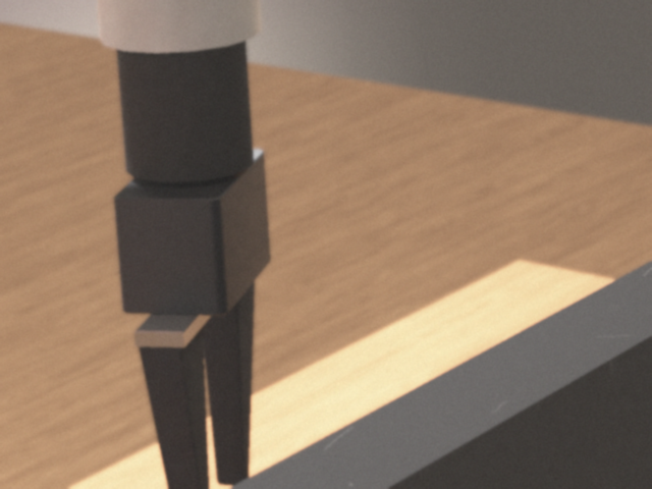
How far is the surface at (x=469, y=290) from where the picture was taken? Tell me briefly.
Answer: Looks like 2268 millimetres.
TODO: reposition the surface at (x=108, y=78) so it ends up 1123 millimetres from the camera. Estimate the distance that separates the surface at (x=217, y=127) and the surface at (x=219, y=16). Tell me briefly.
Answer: It's about 40 millimetres.
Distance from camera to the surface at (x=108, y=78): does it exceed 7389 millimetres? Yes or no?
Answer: No.
